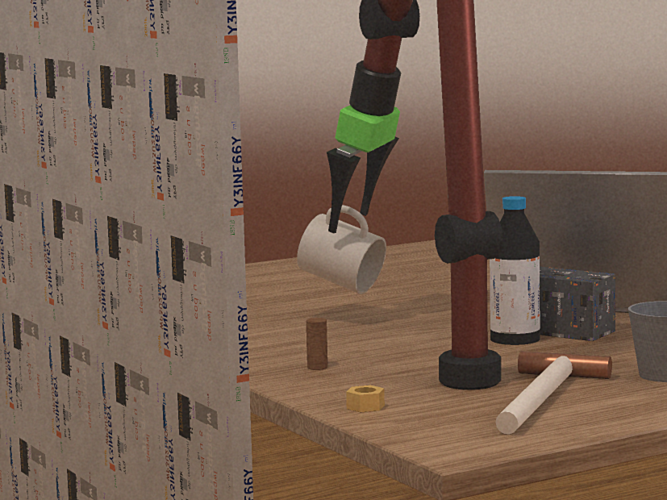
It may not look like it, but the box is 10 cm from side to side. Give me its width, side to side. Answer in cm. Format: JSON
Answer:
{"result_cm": 10}
